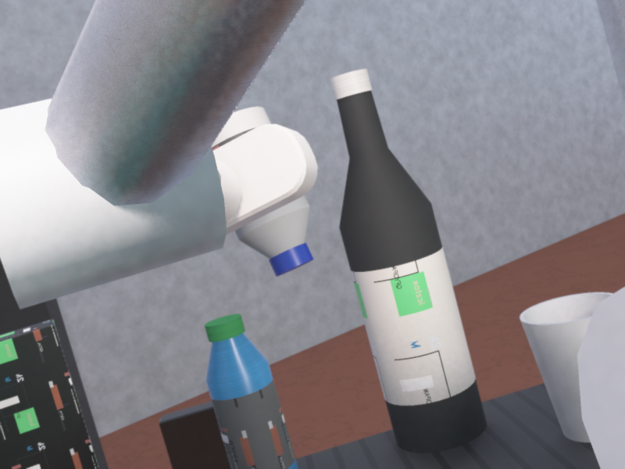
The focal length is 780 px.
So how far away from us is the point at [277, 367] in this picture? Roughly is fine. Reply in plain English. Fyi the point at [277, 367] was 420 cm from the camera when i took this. The point at [277, 367] sits 420 cm from the camera.
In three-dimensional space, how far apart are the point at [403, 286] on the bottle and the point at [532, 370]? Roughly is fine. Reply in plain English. The distance from the point at [403, 286] on the bottle to the point at [532, 370] is 256 cm.
